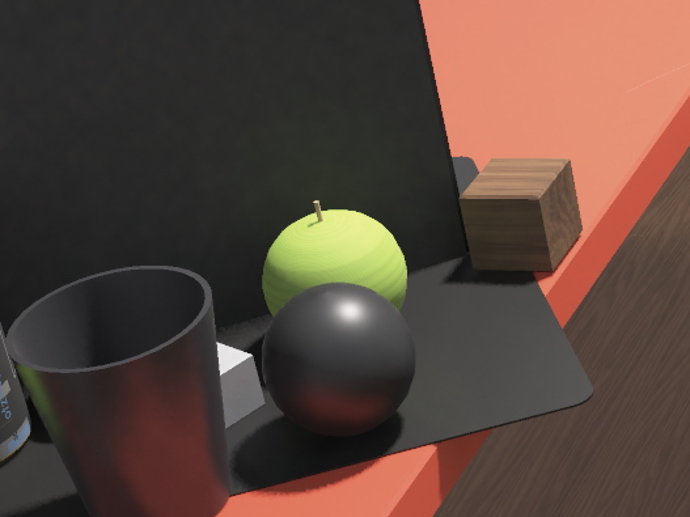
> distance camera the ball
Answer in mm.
1085 millimetres.
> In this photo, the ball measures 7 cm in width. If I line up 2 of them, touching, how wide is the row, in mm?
140 millimetres.
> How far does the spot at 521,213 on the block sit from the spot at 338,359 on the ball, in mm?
176 millimetres.
